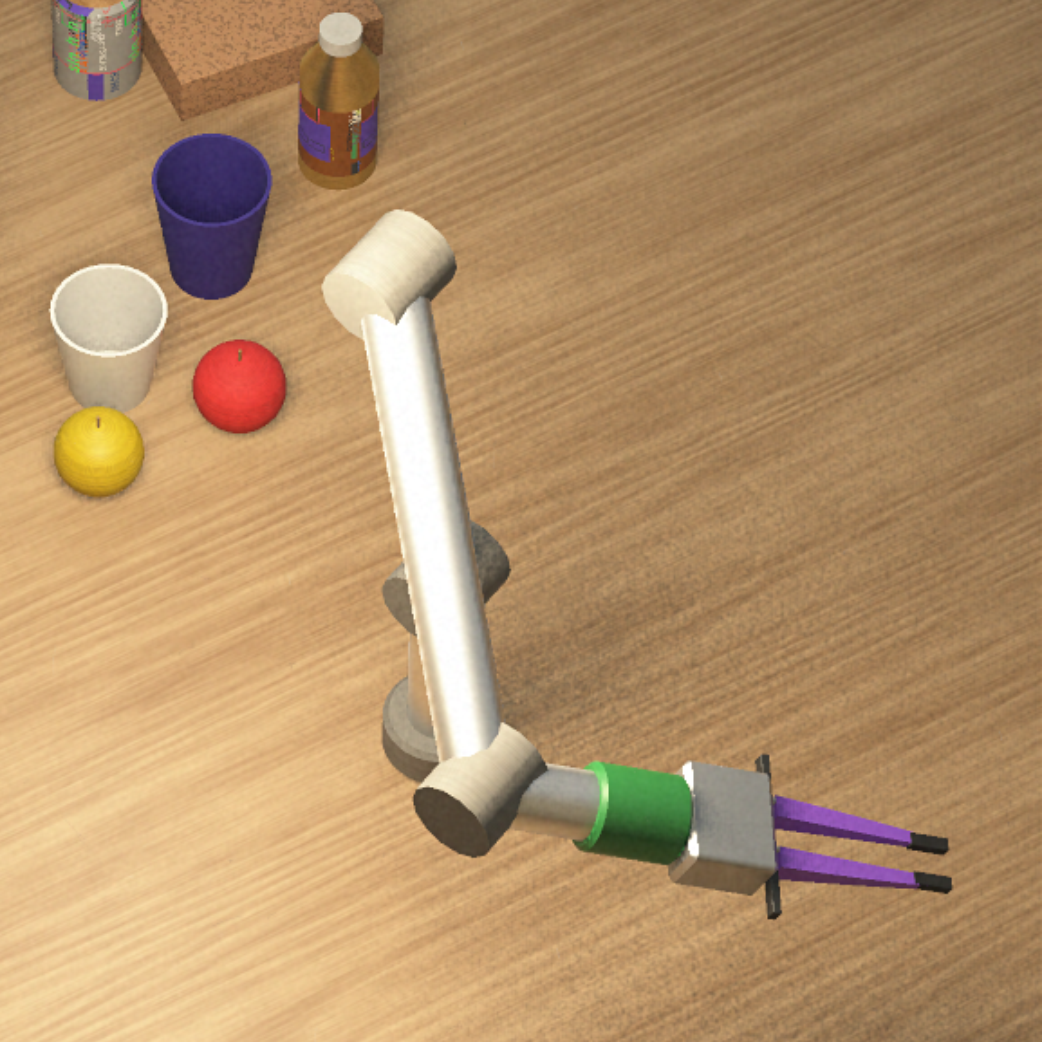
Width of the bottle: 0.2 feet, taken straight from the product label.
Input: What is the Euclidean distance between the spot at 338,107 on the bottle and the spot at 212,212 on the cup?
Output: 0.4 feet.
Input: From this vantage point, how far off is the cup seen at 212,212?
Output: 17.9 feet.
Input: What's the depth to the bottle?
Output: 17.8 feet.
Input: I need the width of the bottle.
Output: 0.2 feet.
